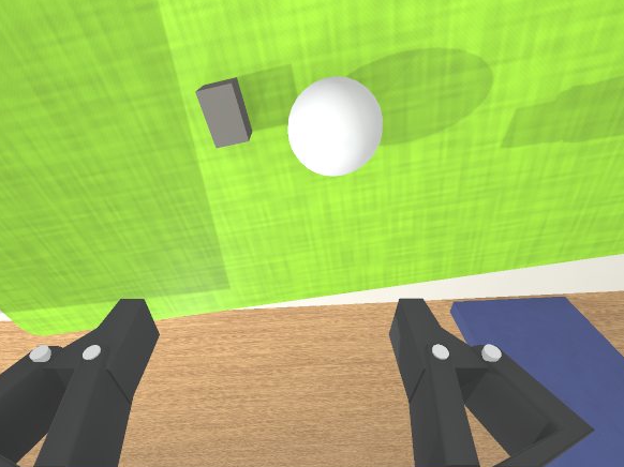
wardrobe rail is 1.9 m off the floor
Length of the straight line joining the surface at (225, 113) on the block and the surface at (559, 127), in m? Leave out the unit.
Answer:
0.2
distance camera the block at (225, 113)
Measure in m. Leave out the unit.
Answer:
0.161
